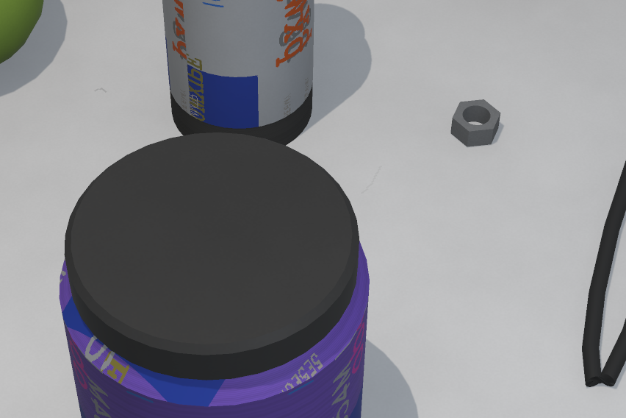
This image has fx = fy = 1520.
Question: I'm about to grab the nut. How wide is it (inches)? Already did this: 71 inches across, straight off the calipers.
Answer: Roughly 0.7 inches. The 71 inches figure must have the wrong number or unit.

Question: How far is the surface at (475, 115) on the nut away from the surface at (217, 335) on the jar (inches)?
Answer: 8.7 inches

